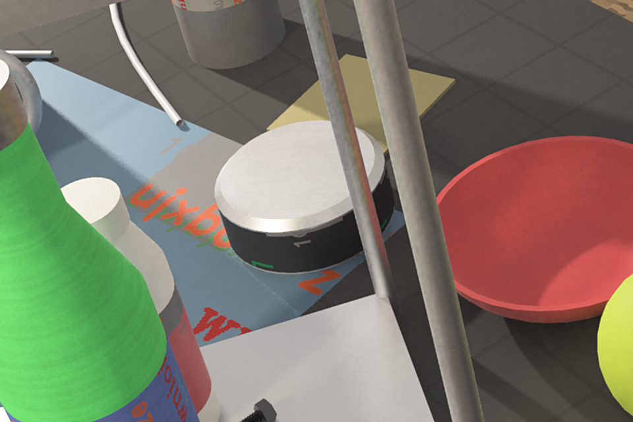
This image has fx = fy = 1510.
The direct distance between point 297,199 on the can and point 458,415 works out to 284 mm.
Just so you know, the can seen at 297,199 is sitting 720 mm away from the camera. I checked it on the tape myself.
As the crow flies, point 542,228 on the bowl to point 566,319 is 83 mm.
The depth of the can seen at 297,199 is 720 mm.
